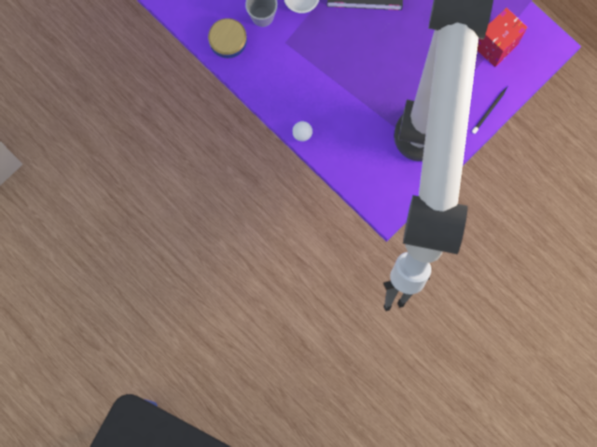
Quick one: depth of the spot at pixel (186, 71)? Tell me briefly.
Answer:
3.51 metres.
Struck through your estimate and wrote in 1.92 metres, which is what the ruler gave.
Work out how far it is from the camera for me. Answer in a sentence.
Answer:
The camera is 1.92 metres from the spot at pixel (186, 71).
